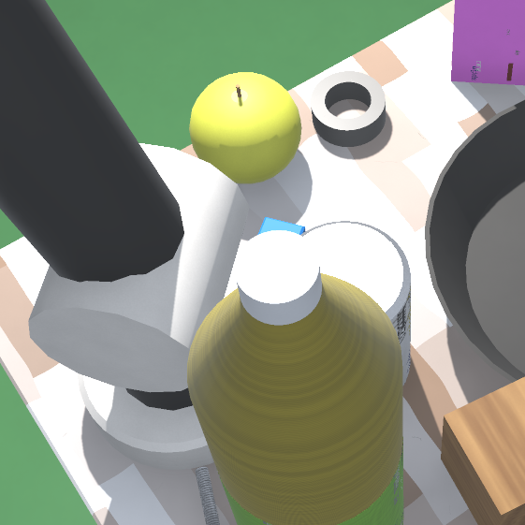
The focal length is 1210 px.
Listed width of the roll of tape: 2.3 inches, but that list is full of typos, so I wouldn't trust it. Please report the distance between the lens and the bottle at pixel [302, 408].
18 inches

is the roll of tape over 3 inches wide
No

